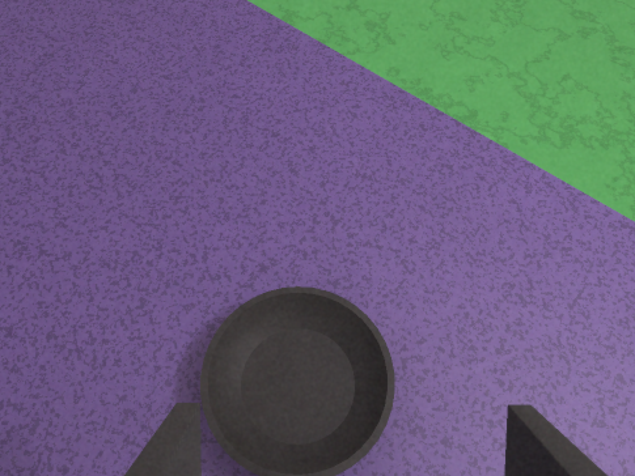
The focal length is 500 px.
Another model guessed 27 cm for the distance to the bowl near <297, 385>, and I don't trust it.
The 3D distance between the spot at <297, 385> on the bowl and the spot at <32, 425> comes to 11.2 cm.
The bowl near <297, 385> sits 21.5 cm from the camera.
